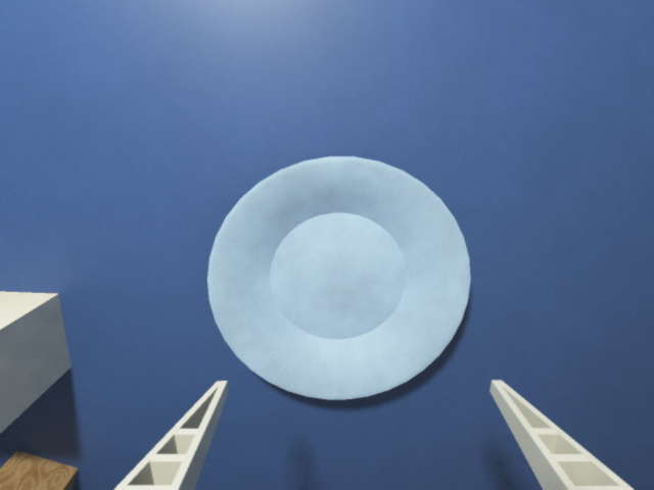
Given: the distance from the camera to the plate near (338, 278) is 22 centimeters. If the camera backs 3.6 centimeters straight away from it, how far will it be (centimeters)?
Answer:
25.6 centimeters
